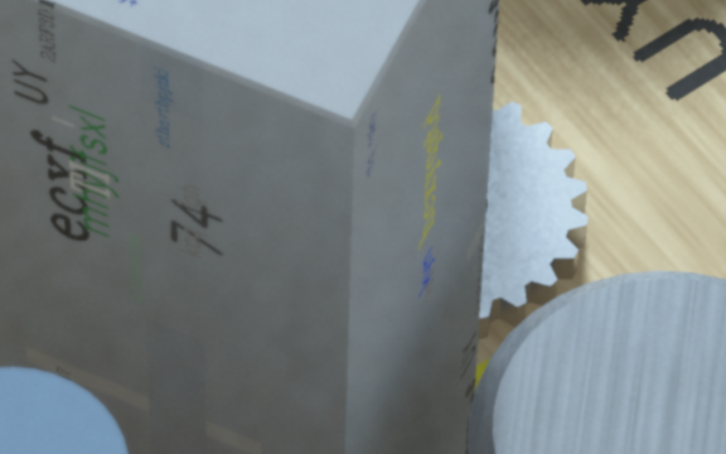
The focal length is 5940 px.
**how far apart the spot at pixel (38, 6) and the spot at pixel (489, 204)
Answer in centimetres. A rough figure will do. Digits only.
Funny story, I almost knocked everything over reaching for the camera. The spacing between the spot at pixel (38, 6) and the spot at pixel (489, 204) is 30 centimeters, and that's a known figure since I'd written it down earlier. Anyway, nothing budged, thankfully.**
30

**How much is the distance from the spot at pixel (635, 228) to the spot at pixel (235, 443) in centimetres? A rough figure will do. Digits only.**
22

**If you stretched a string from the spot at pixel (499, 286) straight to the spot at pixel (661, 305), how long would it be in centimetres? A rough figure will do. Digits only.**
17

